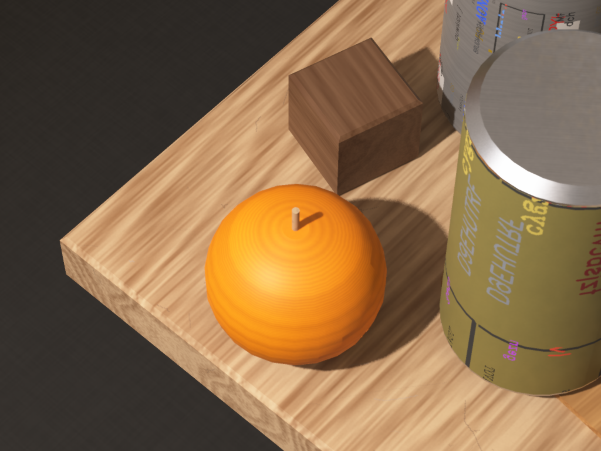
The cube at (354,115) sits 65.4 cm from the camera.
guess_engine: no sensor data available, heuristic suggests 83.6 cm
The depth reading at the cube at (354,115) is 65.4 cm.
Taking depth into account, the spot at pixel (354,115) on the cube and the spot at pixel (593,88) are 12.6 cm apart.
